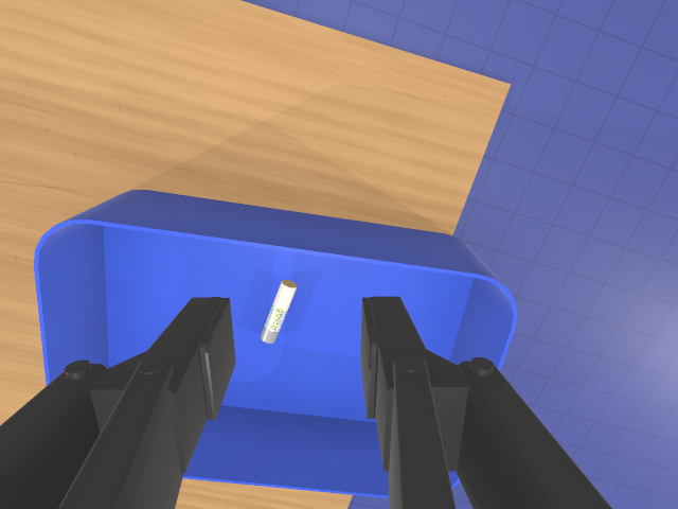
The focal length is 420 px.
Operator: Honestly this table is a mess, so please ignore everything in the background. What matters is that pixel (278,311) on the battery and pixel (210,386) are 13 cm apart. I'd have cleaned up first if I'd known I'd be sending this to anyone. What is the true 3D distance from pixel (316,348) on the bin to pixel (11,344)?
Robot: about 16.4 cm
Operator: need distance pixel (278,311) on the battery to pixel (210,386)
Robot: 13 cm
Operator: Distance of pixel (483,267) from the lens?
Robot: about 17.3 cm
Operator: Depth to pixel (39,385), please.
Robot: about 23.6 cm
